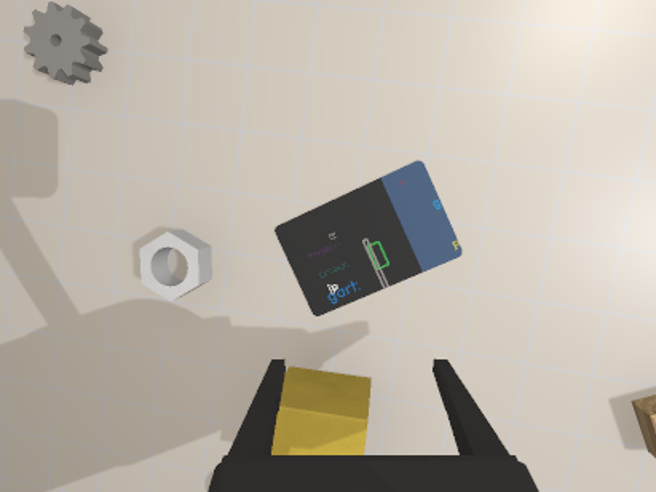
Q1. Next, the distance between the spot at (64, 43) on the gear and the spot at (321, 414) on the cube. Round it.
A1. It's about 9 inches.

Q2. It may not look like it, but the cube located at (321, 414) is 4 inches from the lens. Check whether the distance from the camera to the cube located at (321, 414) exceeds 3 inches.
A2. yep

